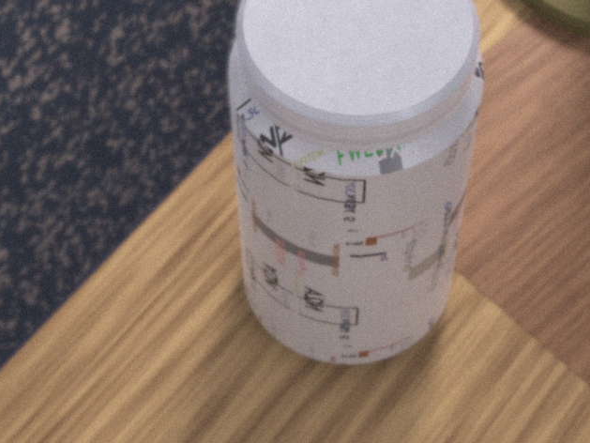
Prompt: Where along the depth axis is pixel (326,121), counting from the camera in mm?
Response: approximately 359 mm

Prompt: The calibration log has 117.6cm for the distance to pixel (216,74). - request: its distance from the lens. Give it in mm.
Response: 1176 mm

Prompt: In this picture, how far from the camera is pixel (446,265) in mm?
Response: approximately 436 mm

